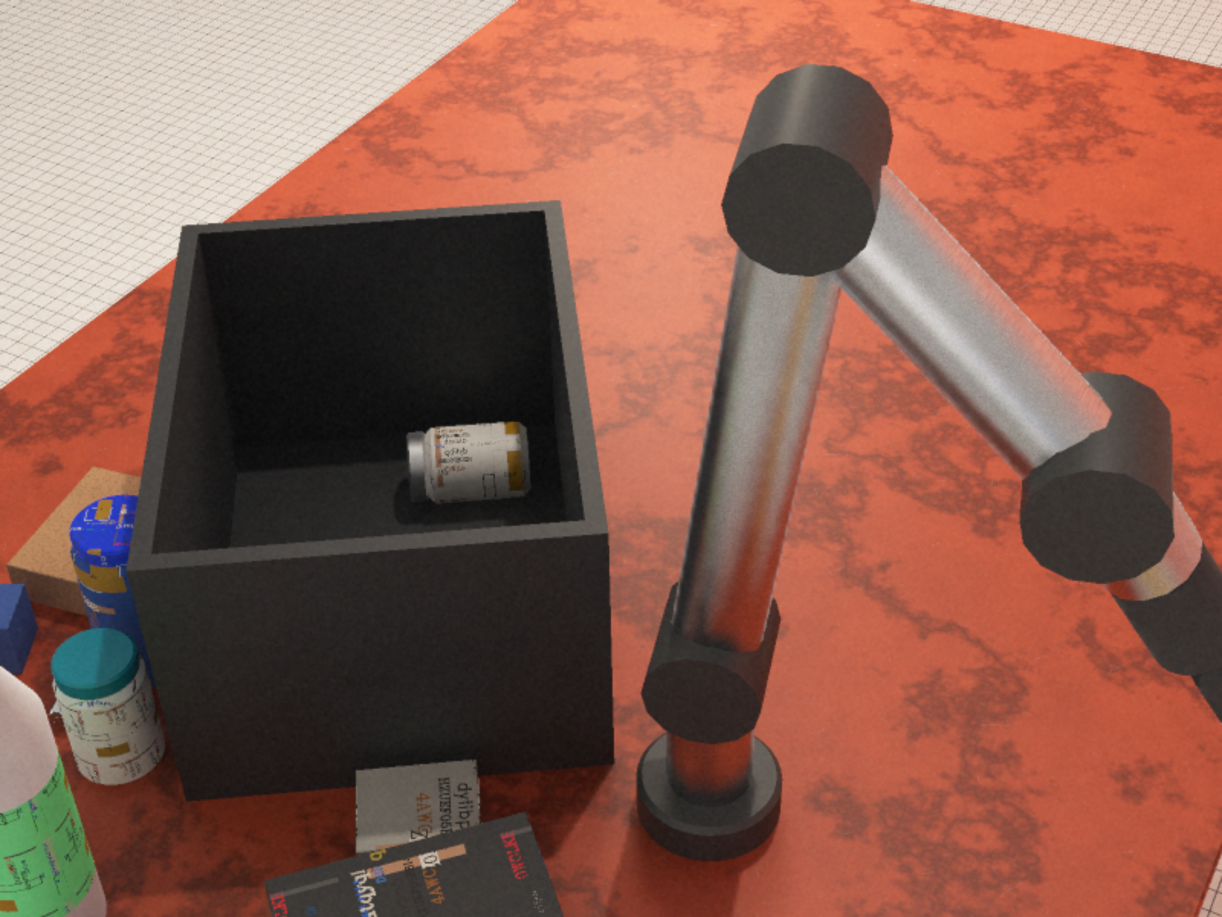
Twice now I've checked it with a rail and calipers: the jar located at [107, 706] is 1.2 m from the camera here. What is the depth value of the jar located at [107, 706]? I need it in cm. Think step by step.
Depth ≈ 120.0 cm (as stated)
No estimate is needed, so the answer is 120.0 cm.
